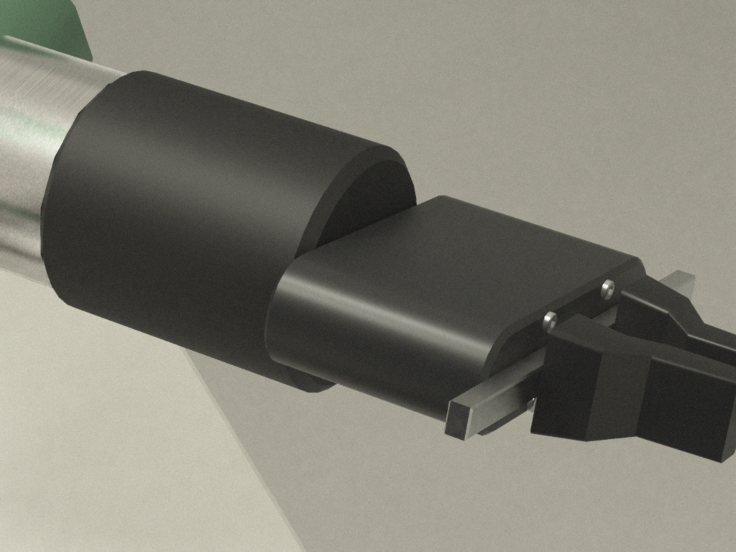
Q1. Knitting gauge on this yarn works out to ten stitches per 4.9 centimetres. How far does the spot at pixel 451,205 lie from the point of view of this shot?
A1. 71.4 centimetres

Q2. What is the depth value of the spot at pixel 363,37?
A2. 211.8 centimetres

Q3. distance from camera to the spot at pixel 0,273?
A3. 94.5 centimetres

